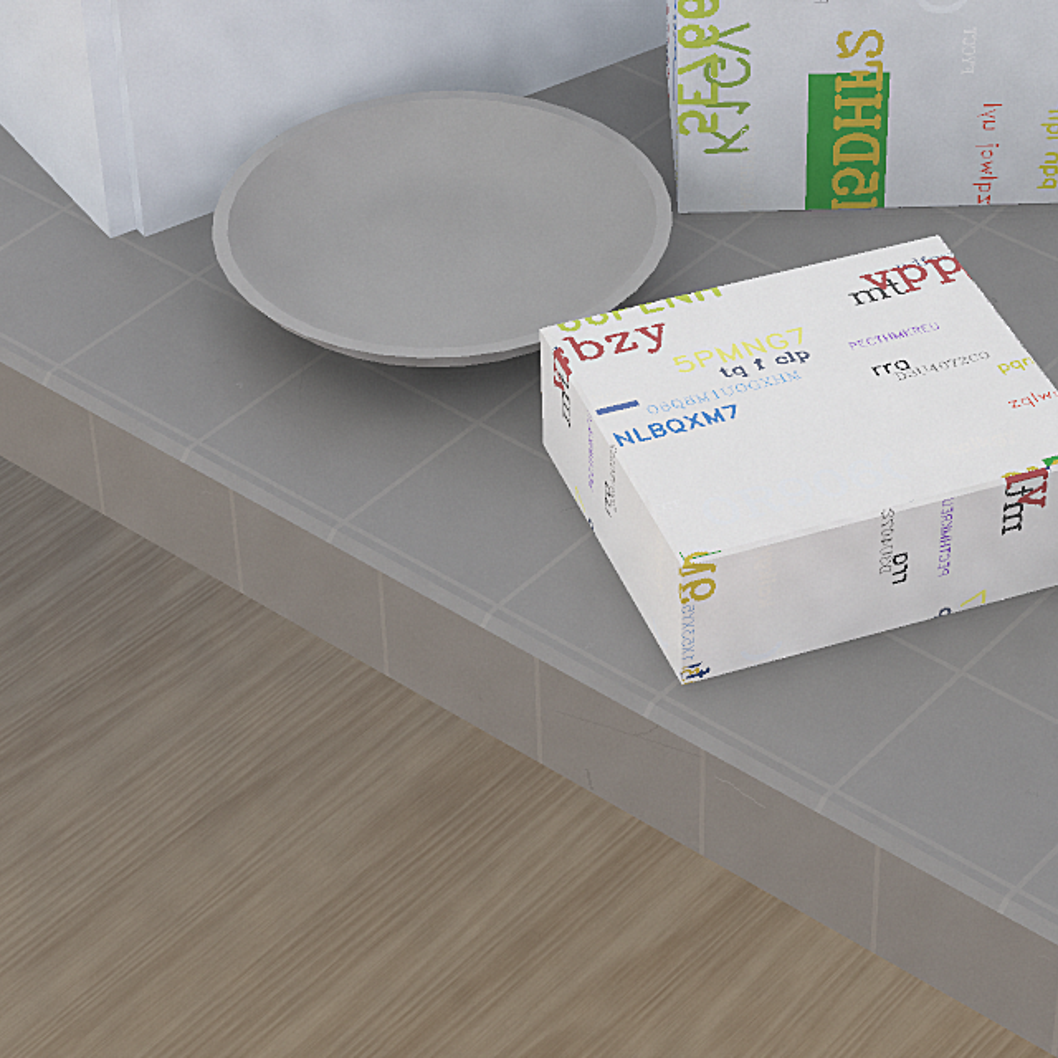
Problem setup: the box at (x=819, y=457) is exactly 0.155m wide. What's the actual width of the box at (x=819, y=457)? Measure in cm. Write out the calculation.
Real size ≈ 15.5 cm (from the question)
There's nothing to calculate: the width is 15.5 cm.
